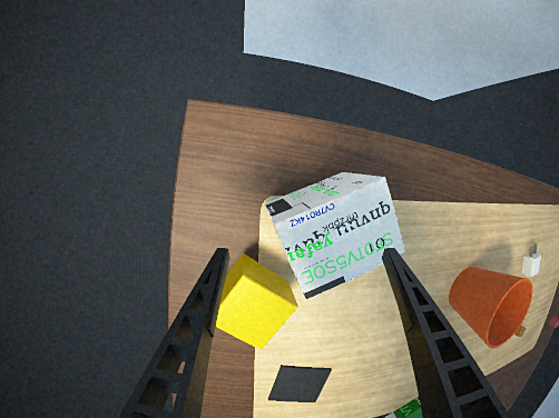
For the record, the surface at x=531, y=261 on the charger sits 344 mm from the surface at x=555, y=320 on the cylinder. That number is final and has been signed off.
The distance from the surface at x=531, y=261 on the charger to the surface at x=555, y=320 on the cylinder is 344 mm.
